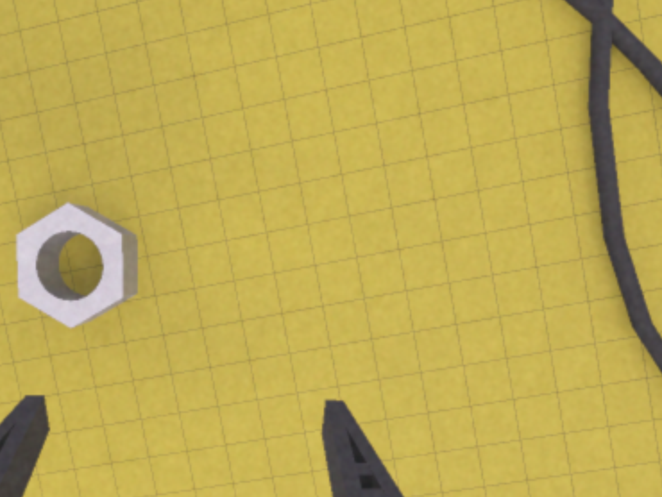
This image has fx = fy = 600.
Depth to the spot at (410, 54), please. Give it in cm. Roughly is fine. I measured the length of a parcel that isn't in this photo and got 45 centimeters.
23 centimeters
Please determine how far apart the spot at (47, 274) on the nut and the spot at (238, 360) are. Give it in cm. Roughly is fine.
8 centimeters
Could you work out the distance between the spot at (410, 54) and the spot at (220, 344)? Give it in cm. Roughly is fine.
13 centimeters
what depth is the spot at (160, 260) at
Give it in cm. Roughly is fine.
22 centimeters
